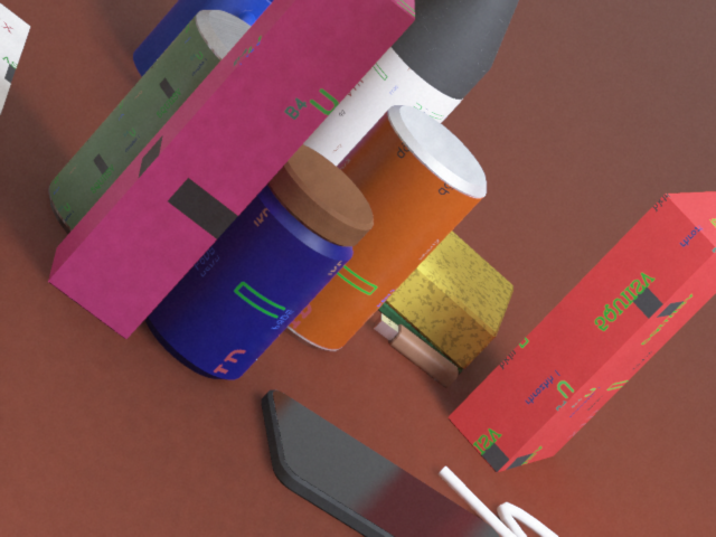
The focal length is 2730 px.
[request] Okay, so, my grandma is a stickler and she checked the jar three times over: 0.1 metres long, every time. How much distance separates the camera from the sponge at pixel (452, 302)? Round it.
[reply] 1.3 metres
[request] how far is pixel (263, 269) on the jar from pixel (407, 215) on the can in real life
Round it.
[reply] 0.1 metres
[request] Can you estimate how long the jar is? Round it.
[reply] 0.1 metres
